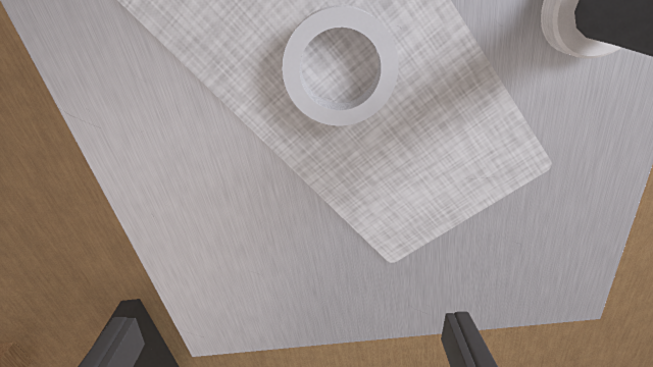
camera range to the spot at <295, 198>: 0.441 metres
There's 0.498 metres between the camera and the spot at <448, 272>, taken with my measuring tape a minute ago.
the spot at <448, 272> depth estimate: 0.498 metres
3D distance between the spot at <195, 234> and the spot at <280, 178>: 0.141 metres
